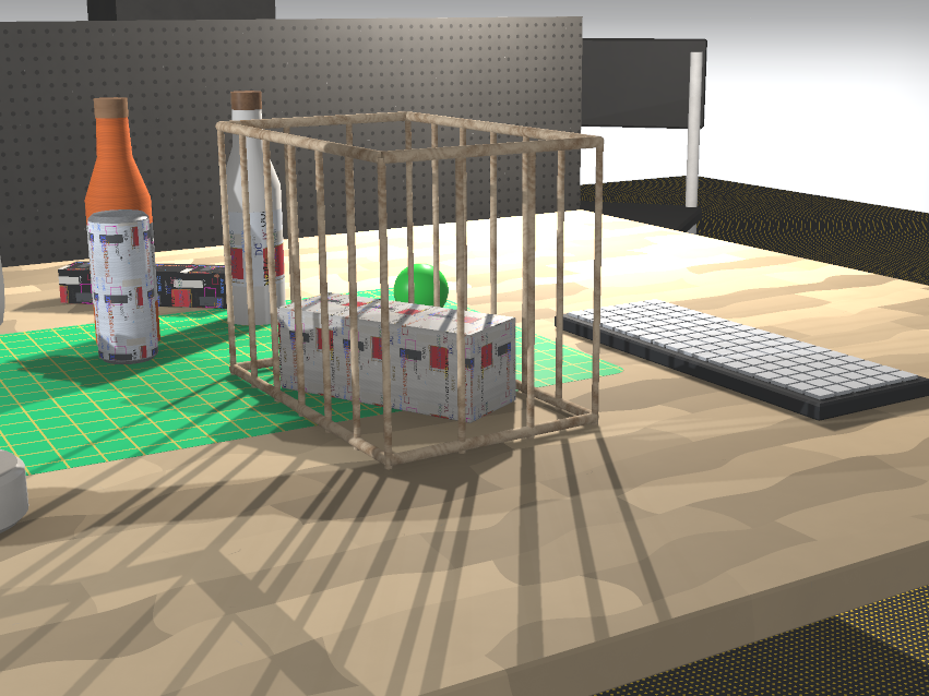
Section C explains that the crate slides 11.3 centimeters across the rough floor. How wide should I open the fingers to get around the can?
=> 5.2 centimeters
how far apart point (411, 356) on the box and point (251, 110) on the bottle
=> 39.3 centimeters
